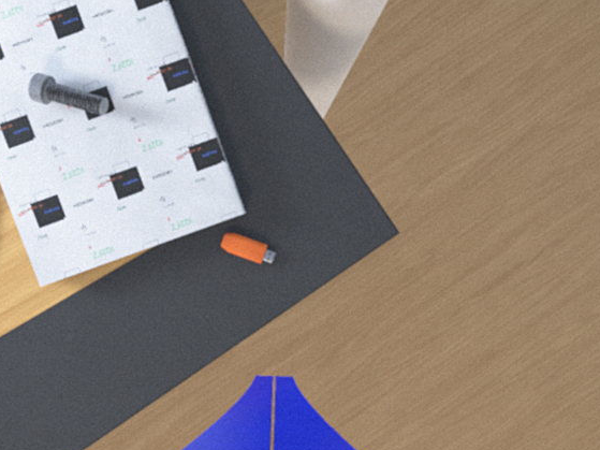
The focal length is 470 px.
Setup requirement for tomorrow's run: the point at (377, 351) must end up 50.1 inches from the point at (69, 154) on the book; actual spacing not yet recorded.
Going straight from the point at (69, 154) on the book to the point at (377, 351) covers 41.5 inches.
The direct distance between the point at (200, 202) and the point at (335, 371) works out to 39.5 inches.
